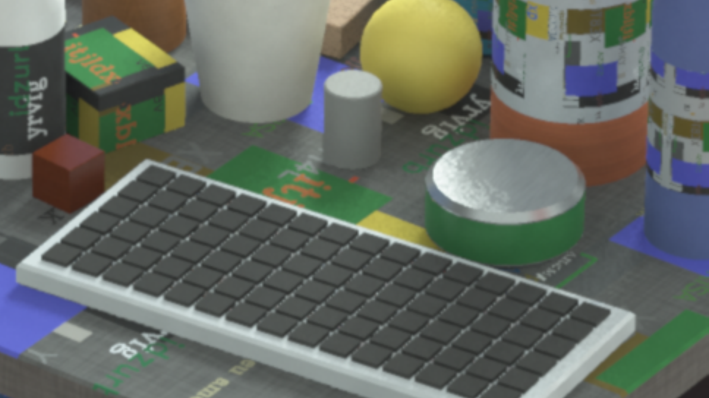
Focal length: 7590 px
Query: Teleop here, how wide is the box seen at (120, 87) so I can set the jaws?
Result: 7 cm
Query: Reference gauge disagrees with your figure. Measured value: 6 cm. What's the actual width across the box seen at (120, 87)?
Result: 6 cm
